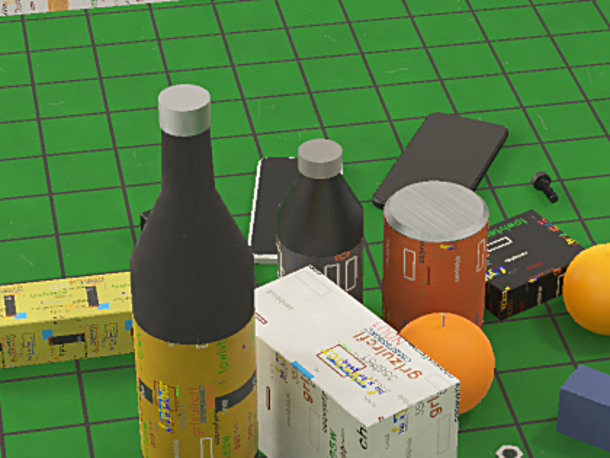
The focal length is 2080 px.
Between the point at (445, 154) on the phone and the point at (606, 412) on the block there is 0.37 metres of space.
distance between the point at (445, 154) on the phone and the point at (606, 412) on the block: 0.37 metres
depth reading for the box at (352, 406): 1.28 metres
